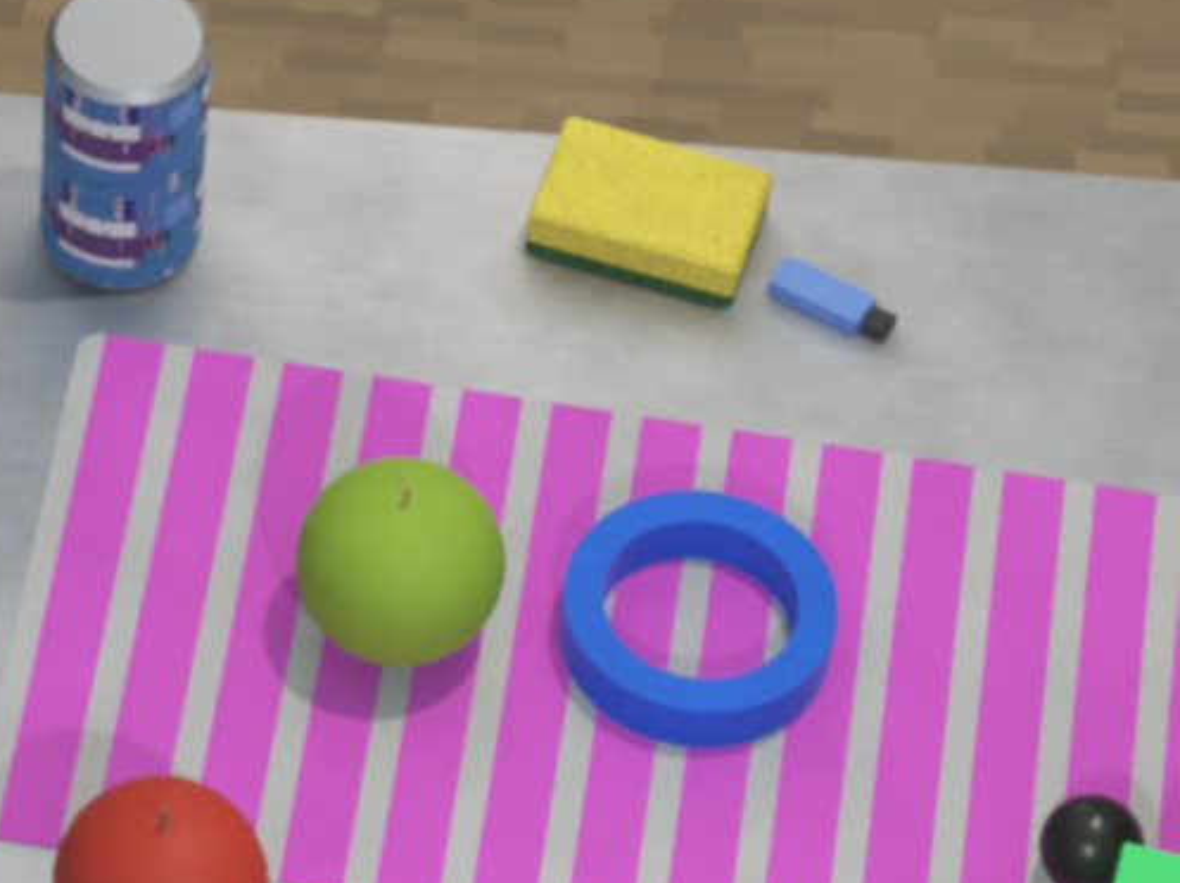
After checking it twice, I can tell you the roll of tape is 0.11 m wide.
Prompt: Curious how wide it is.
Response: 0.11 m wide.

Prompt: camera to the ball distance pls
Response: Depth: 2.62 m.

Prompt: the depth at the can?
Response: 2.76 m.

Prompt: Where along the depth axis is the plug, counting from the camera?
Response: The depth is 2.83 m.

